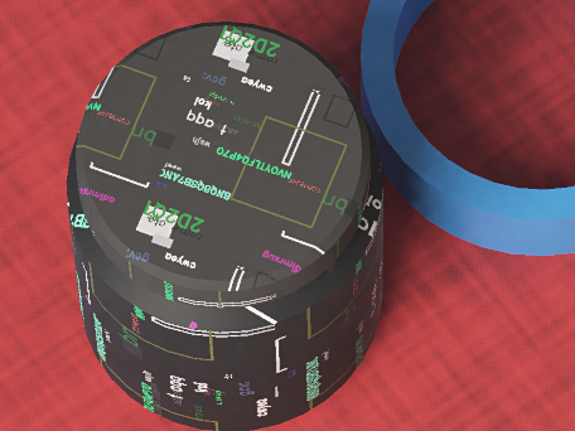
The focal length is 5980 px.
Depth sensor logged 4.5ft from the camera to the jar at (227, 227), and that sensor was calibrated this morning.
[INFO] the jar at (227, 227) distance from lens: 4.5ft
